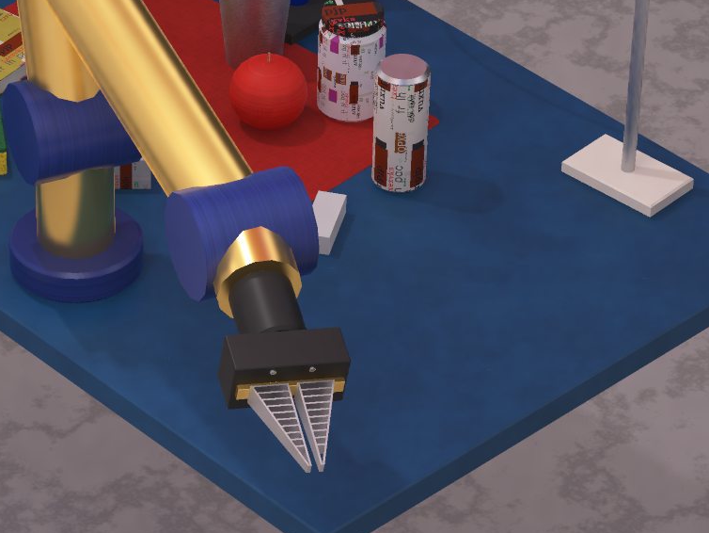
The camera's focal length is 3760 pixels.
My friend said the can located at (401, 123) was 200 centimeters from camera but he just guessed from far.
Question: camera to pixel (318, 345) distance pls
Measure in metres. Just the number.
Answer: 3.13

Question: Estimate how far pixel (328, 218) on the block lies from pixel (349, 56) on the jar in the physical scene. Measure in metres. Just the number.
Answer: 0.2

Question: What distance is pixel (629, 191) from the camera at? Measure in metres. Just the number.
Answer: 3.66

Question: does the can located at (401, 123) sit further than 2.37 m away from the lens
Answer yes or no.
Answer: yes

